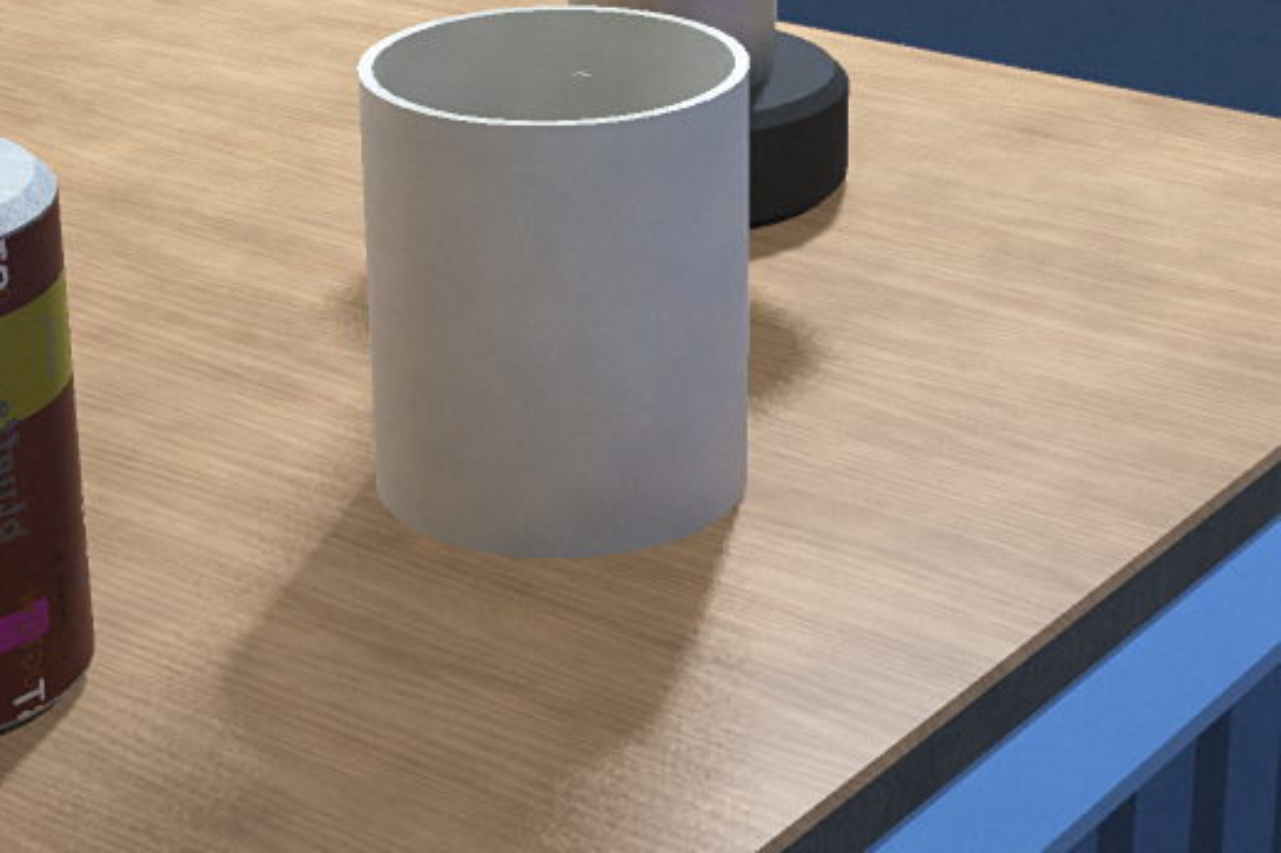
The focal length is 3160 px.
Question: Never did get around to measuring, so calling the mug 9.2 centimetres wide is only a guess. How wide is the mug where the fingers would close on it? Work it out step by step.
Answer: Depth ≈ 70.5 cm
Edge pixels: (367, 281), (746, 281)
Apparent size = 746 - 367 = 379 px
Real size = depth × apparent size / focal length = 70.5 × 379 / 3160 = 8.5 cm
